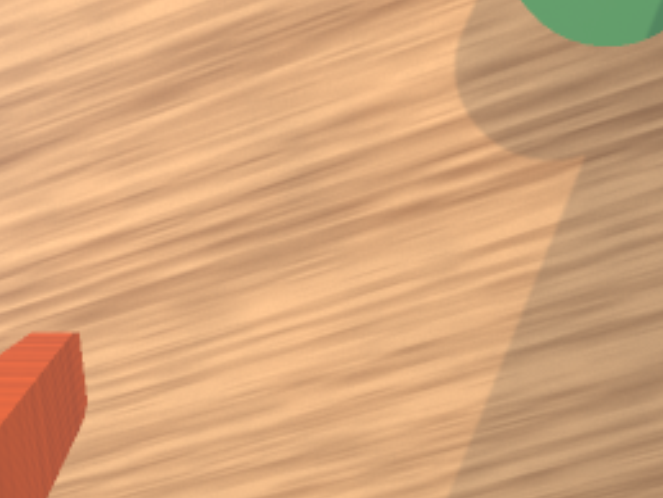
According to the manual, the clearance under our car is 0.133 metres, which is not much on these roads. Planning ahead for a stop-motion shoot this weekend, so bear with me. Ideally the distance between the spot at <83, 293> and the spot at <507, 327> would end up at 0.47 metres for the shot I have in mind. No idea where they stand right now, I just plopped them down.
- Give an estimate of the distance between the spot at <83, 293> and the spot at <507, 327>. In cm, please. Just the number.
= 12.2
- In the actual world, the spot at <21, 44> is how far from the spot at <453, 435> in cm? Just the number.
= 16
